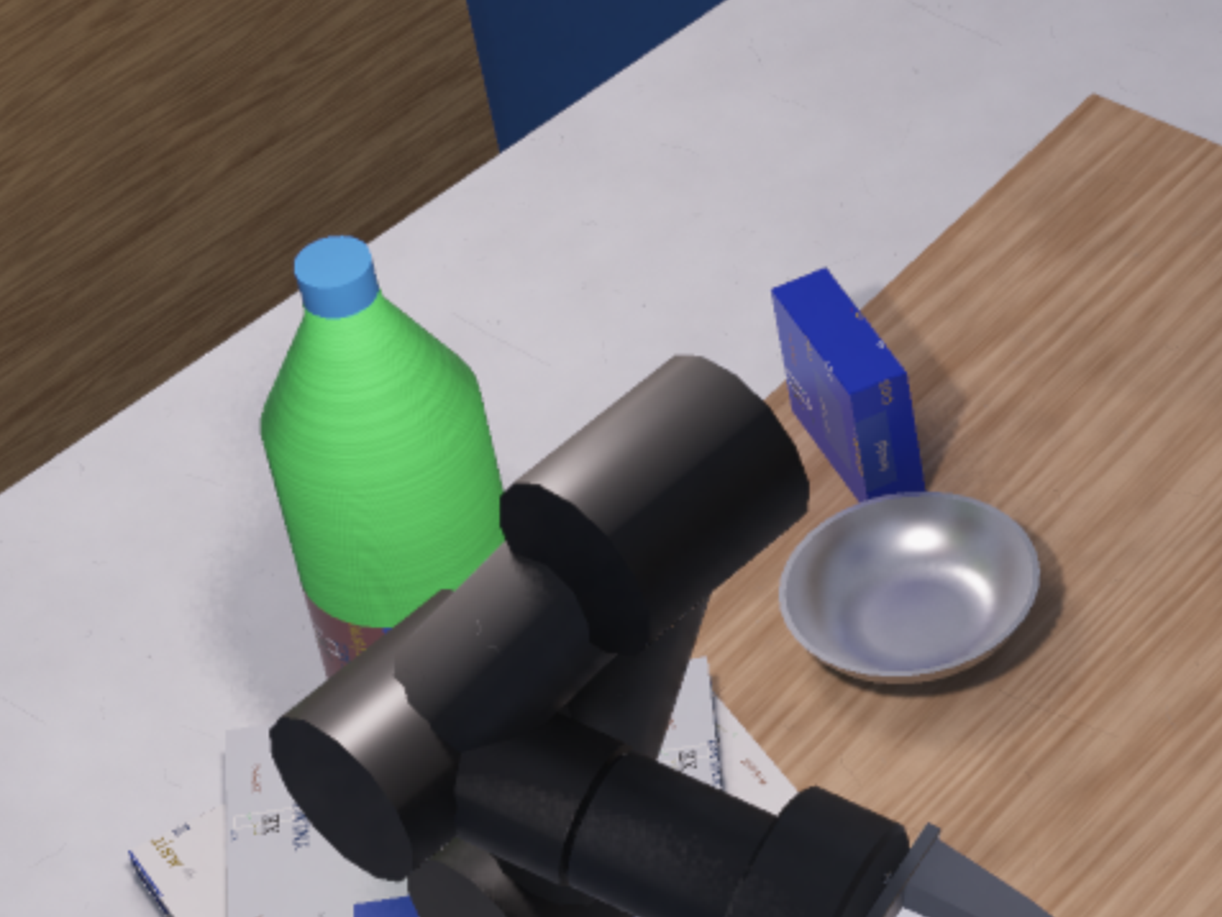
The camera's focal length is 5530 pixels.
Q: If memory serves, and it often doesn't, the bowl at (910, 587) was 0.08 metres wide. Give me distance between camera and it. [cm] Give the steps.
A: Real span ≈ 11.3 cm
Edges: (780, 587), (1036, 587)
Span in pixels = 1036 - 780 = 256 px
Depth = focal length × real span / span in pixels = 5530 × 11.3 / 256 = 244.1 cm
